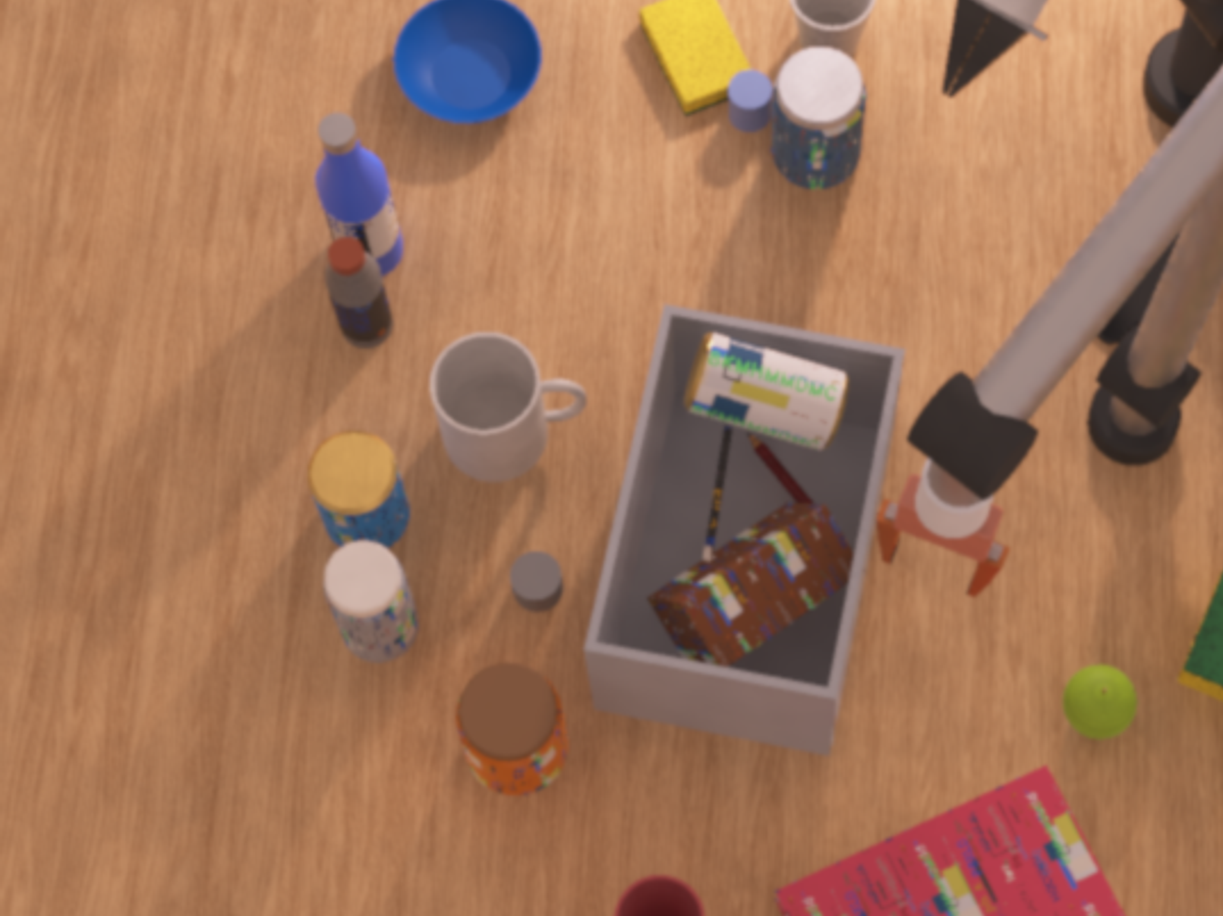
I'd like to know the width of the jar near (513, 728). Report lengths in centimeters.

Maybe 8 cm.

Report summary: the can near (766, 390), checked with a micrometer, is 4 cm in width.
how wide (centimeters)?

4 cm

